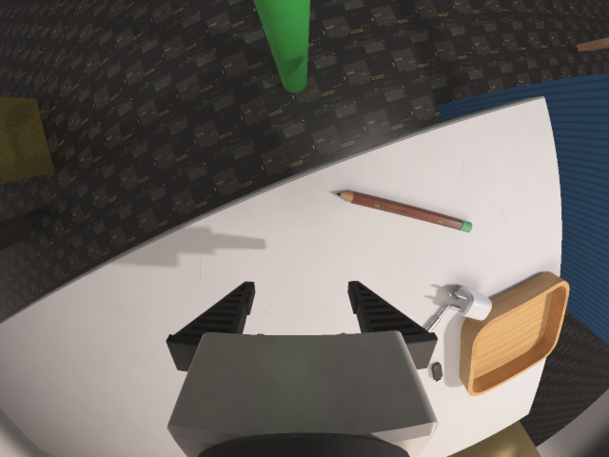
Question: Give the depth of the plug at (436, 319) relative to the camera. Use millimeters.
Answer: 253

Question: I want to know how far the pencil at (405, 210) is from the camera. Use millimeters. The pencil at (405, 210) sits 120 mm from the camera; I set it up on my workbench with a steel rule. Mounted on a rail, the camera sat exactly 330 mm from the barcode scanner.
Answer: 120

